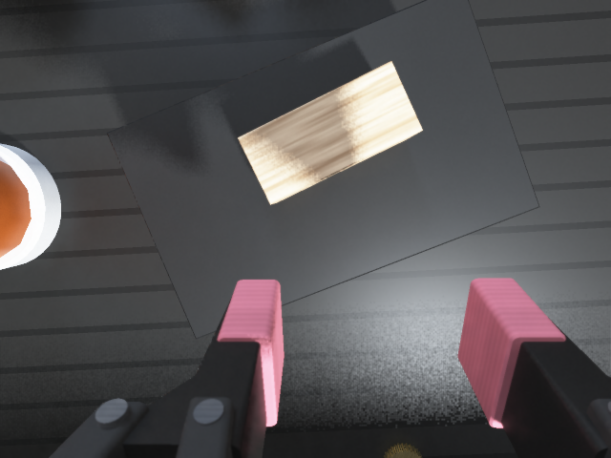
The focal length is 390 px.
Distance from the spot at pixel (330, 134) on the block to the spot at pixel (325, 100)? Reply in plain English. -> Roughly 14 millimetres.
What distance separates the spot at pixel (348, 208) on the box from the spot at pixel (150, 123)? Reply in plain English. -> 108 millimetres
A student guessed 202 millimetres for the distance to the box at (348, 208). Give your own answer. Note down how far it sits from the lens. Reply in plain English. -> 194 millimetres from the camera.
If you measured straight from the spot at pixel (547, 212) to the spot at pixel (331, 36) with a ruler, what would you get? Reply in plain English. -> Just about 197 millimetres.
